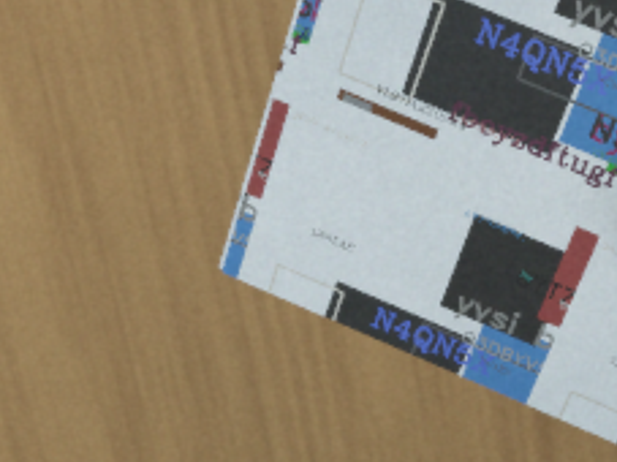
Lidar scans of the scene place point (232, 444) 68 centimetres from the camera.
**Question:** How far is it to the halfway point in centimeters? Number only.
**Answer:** 34

